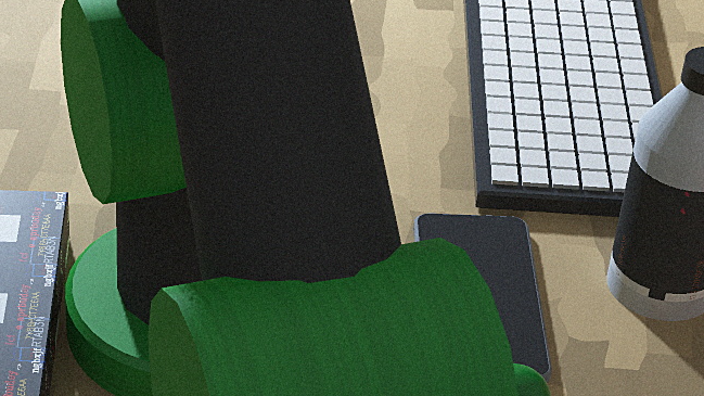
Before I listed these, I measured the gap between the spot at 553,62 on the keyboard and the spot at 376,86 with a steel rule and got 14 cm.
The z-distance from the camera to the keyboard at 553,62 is 143 cm.
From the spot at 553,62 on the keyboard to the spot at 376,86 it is 14 cm.
